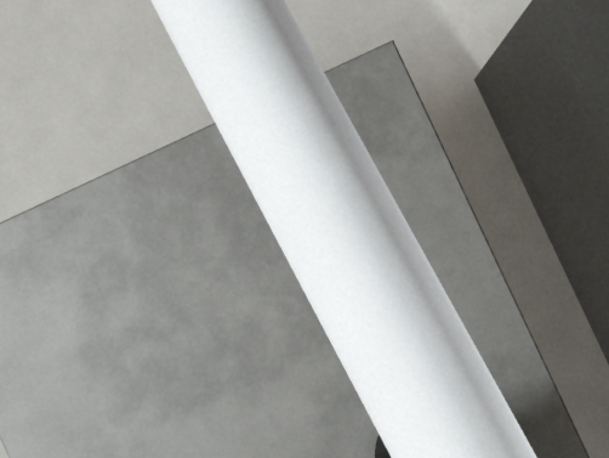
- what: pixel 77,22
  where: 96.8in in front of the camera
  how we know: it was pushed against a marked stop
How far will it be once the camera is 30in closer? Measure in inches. 66.8in
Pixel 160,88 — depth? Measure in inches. 96.5in
